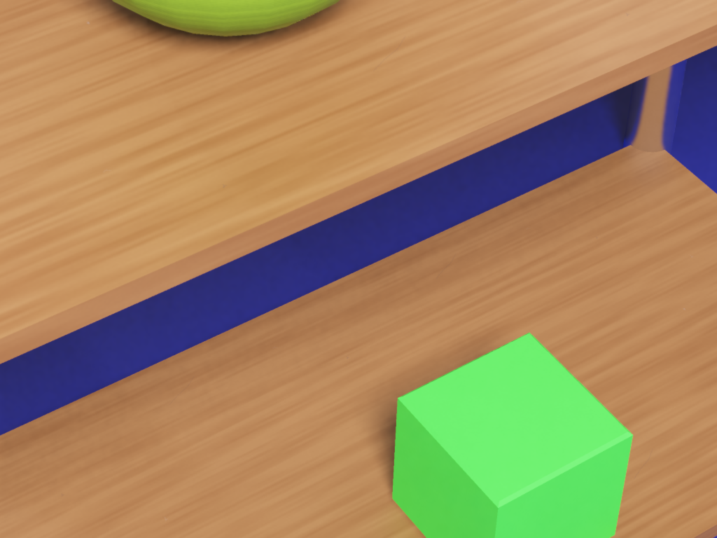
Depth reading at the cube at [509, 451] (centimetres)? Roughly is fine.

56 centimetres

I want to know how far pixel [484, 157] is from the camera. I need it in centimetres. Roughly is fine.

74 centimetres

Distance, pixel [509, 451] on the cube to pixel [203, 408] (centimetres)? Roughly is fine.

12 centimetres

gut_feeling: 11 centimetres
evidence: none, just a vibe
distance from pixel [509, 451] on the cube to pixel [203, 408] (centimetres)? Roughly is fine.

12 centimetres

